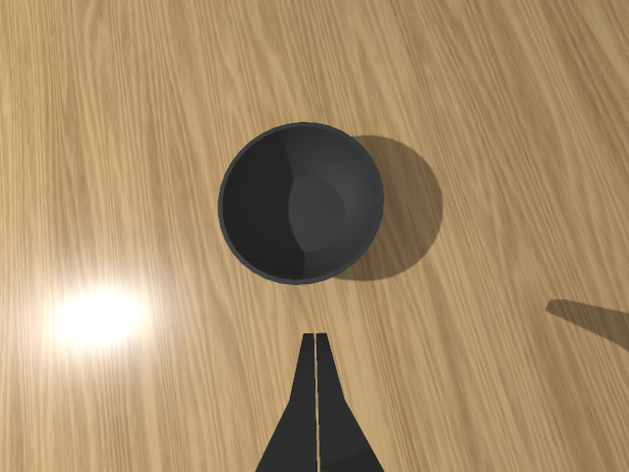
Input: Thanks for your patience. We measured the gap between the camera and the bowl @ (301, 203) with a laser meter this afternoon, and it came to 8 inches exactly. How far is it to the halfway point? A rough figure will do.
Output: 4 inches
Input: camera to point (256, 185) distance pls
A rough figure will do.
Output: 8 inches
